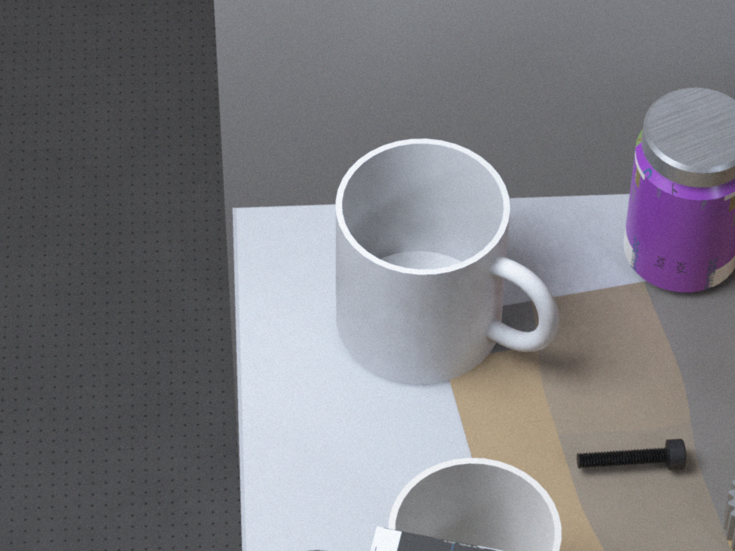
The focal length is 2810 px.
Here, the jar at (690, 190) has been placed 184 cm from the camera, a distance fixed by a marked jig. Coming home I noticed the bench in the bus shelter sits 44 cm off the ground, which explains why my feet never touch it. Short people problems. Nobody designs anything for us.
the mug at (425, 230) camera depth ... 192 cm
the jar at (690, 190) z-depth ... 184 cm
